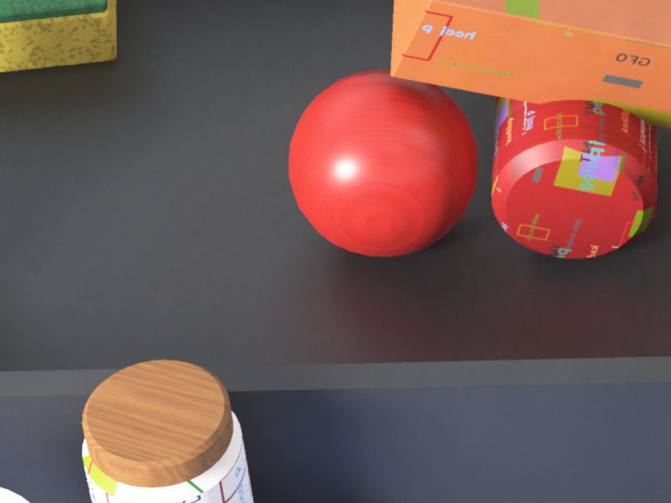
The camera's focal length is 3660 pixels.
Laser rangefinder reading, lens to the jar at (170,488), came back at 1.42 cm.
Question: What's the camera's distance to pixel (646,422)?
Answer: Approximately 1.47 m.

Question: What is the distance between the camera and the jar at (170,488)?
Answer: About 1.42 m, going by the photo. Is 1.42 cm a typo?

